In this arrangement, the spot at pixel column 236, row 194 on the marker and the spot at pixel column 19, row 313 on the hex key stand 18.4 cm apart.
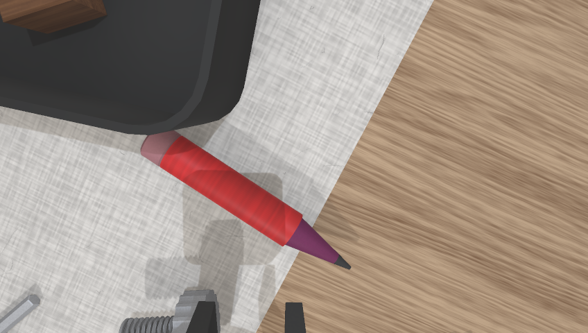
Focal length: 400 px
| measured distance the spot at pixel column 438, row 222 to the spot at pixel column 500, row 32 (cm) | 12.8 |
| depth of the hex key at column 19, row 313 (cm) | 28.6 |
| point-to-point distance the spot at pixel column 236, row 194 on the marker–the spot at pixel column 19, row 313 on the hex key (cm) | 18.4 |
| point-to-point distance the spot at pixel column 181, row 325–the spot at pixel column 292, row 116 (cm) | 14.7 |
